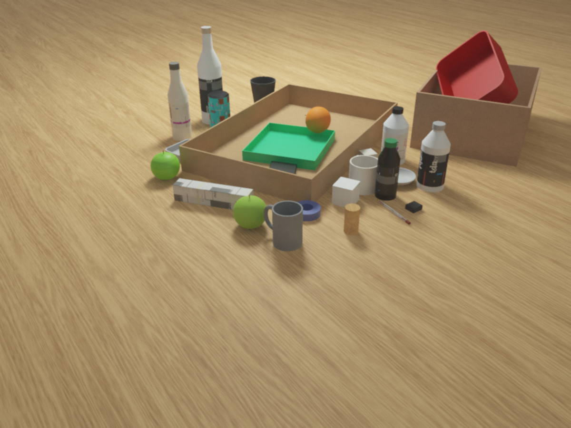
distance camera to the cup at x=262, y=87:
182.9 cm
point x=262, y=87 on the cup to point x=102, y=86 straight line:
70.9 cm
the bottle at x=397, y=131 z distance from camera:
146.2 cm
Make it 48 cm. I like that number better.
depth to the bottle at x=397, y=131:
146.2 cm
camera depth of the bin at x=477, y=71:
166.9 cm
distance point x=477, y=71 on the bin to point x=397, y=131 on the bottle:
41.6 cm
